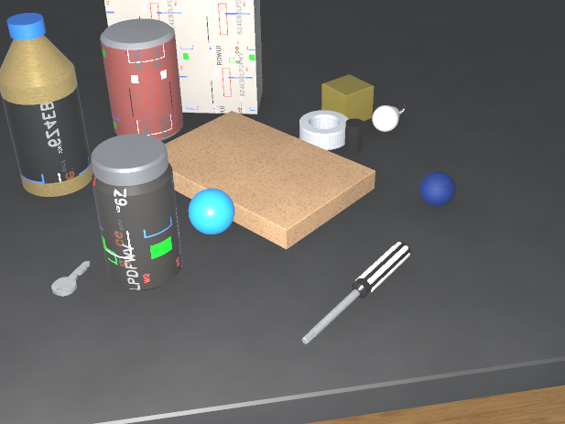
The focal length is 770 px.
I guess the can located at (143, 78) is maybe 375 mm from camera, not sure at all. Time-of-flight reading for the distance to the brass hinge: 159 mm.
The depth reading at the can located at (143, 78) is 753 mm.
